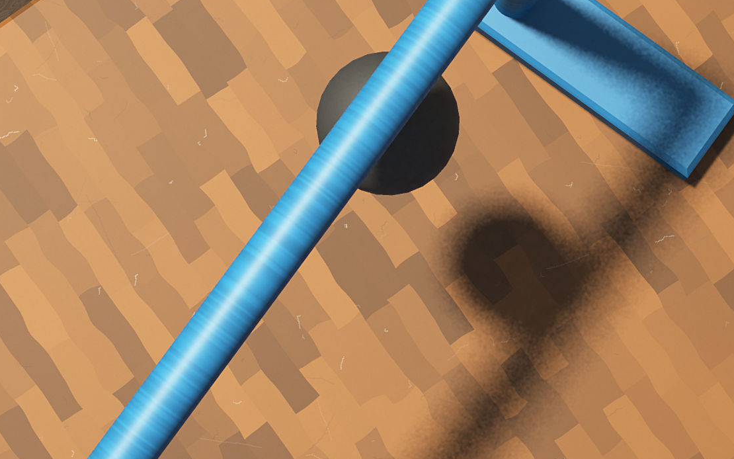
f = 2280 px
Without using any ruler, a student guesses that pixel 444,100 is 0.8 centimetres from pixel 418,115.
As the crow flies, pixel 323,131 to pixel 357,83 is 1.7 centimetres.
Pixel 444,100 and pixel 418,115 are 1.1 centimetres apart.
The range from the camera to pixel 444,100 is 62.2 centimetres.
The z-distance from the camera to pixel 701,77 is 74.3 centimetres.
